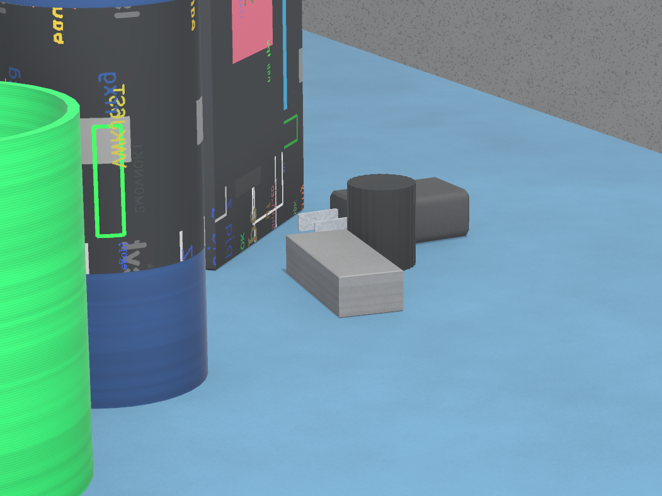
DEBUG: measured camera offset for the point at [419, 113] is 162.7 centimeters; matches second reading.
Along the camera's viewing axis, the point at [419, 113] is 162.7 centimeters out.
